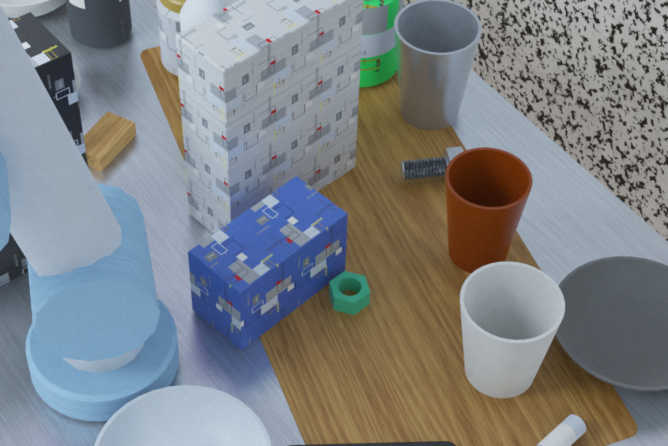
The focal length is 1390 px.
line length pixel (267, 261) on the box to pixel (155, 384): 5.3 in
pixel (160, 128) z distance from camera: 53.5 in
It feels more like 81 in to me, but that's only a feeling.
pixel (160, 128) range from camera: 53.5 in
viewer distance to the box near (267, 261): 45 in
